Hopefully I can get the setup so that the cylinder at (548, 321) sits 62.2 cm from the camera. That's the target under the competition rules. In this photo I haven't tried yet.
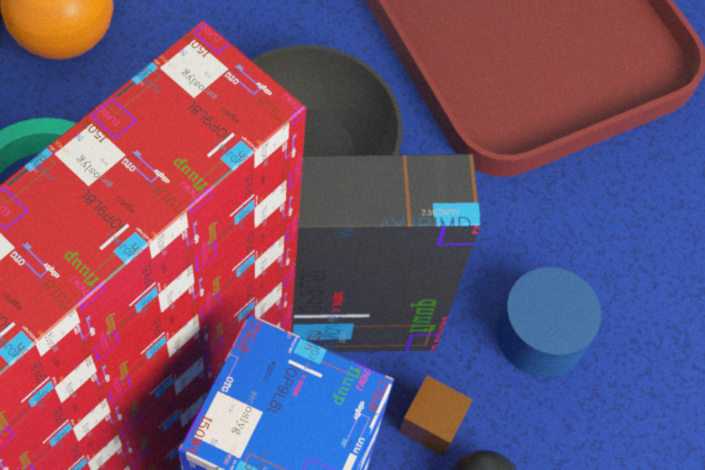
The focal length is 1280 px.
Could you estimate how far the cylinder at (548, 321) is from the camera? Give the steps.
True span ≈ 5.2 cm
Opposite edges: (508, 295), (587, 348)
Span in the image = sqrt((587 - 508)^2 + (348 - 295)^2) = 95 px
Distance from the camera = focal length * true span / span in the image = 1280 * 5.2 / 95 = 70.1 cm
